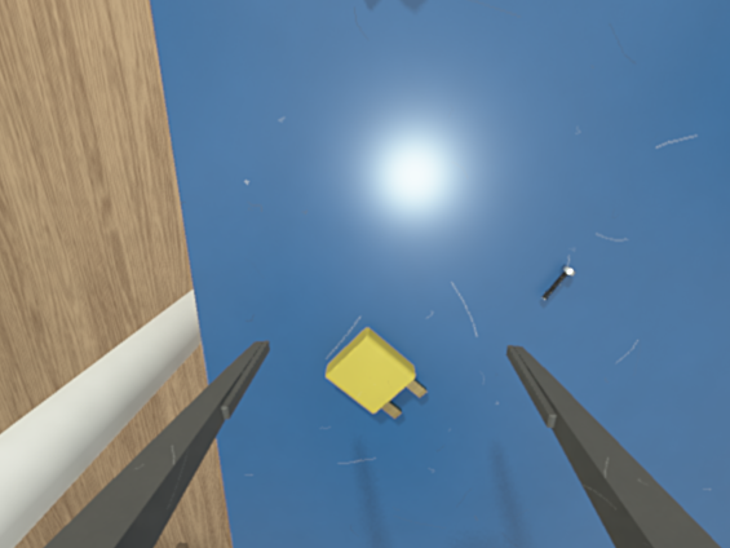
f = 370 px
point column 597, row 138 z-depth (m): 0.183
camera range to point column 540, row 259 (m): 0.204
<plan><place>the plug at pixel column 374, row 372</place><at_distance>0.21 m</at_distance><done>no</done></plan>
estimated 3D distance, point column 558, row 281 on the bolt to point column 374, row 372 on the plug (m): 0.116
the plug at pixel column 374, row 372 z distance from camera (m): 0.213
